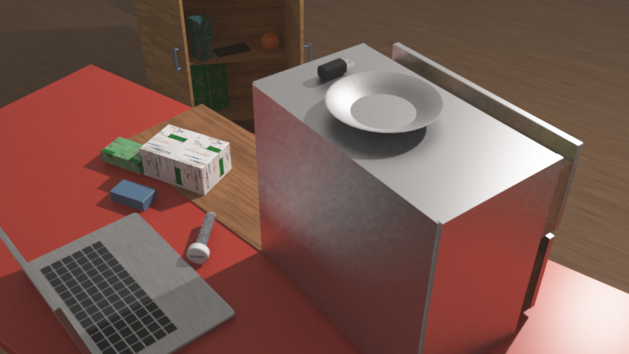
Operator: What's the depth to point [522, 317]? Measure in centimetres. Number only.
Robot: 111.3
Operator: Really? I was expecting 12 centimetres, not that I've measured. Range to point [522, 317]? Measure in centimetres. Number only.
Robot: 111.3
